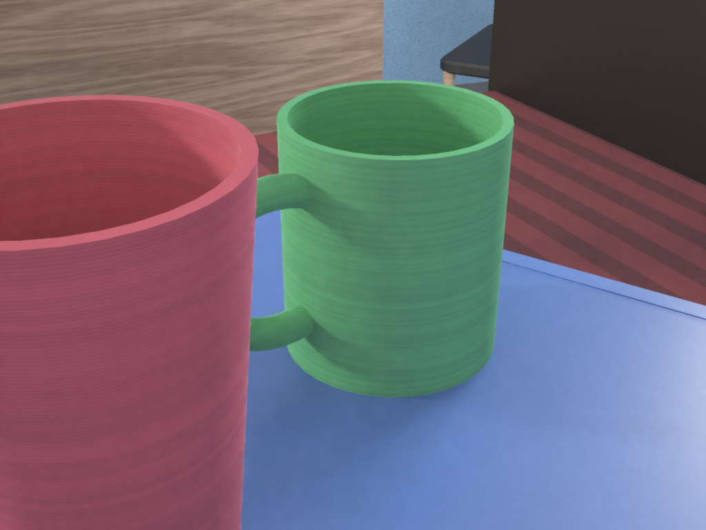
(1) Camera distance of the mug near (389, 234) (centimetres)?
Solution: 24.8
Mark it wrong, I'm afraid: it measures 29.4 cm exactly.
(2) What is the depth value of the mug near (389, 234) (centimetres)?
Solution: 29.4
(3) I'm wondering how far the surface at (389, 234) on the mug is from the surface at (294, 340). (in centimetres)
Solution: 5.7
